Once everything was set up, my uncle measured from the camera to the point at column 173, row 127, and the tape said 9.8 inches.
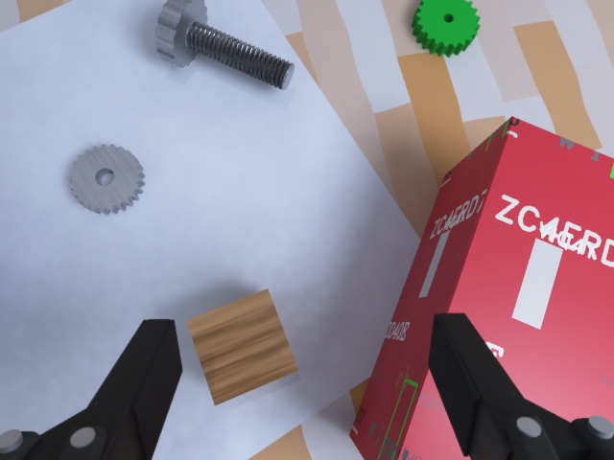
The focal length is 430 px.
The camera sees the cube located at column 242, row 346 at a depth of 7.5 inches.
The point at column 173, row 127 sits 9.8 inches from the camera.
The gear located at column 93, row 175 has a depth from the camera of 9.1 inches.
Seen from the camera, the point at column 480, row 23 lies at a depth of 10.9 inches.
